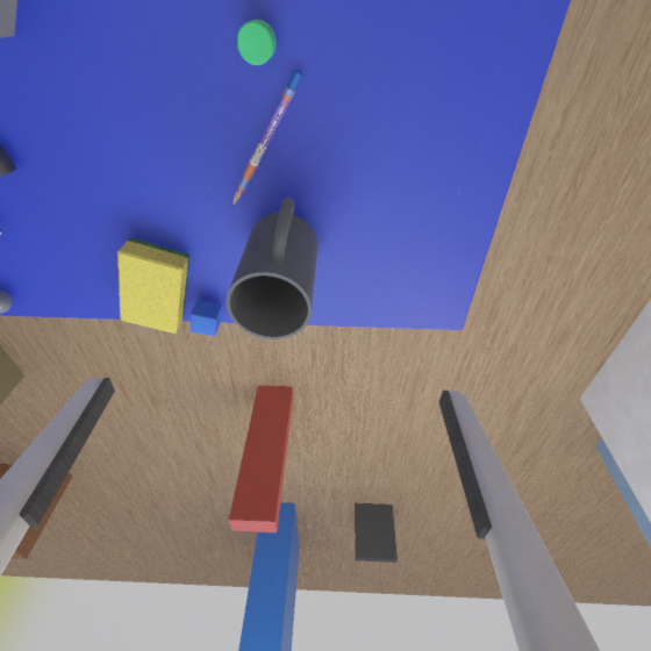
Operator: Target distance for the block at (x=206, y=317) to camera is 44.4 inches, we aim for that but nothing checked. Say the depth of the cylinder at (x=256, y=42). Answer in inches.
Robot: 10.7 inches, roughly.
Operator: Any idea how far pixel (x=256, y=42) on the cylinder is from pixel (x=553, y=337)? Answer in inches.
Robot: Straight line: 62.5 inches.
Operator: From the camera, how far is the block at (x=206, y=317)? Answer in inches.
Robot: Around 17.2 inches.
